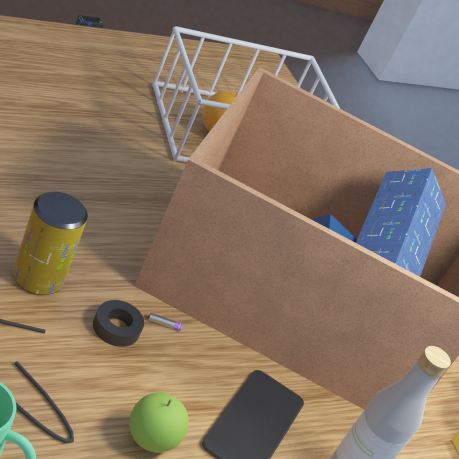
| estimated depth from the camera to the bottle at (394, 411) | 103.5 centimeters |
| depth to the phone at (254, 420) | 115.1 centimeters |
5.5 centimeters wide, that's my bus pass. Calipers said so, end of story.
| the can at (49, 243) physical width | 6.4 centimeters |
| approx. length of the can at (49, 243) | 13.3 centimeters |
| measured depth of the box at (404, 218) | 122.7 centimeters |
